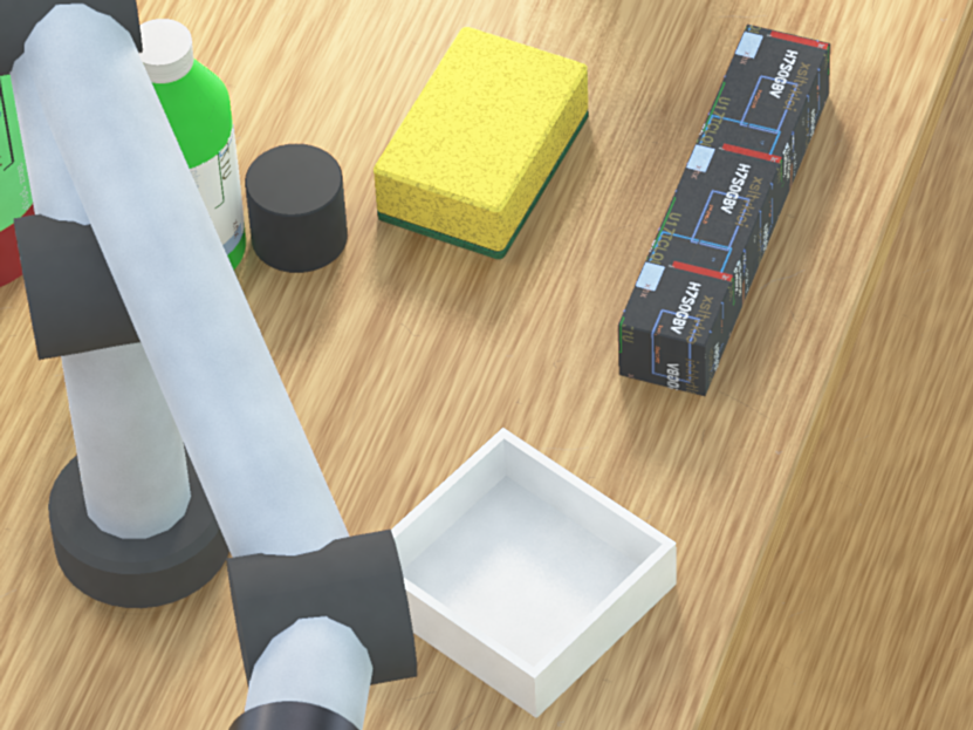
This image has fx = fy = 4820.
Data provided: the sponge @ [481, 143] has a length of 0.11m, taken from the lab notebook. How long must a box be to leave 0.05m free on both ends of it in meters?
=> 0.21m
